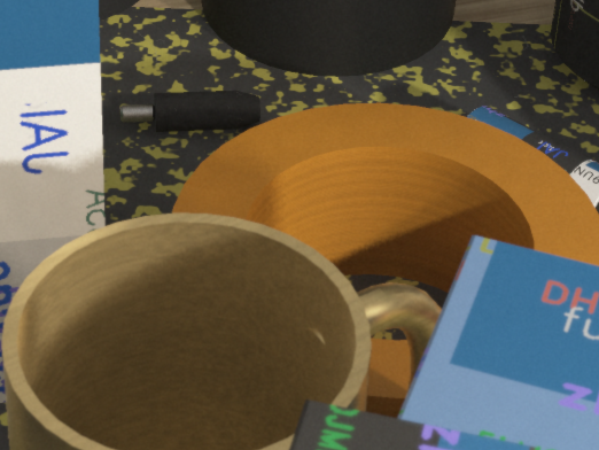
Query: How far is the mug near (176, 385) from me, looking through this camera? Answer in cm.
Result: 45
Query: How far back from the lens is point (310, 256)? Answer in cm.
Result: 41.1
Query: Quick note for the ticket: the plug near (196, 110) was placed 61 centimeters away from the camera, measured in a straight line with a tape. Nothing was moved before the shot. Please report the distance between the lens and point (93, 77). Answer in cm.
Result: 46
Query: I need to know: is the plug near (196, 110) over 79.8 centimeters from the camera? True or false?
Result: false
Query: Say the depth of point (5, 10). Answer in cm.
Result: 44.3
